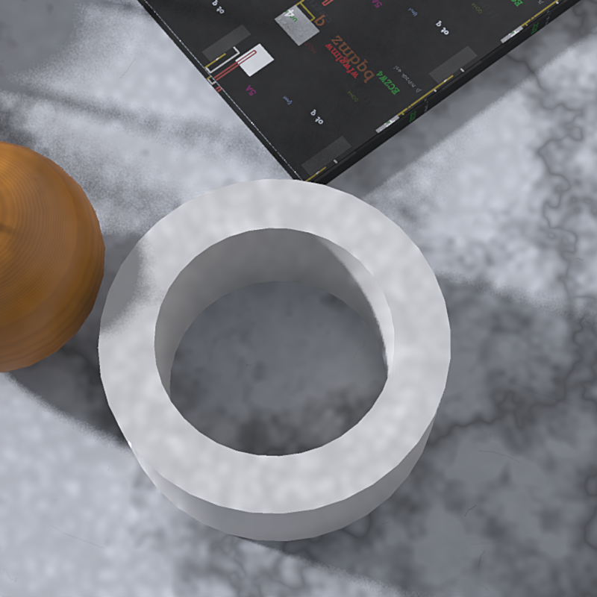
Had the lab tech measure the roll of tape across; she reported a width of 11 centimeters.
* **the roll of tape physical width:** 11 centimeters
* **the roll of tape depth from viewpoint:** 44 centimeters
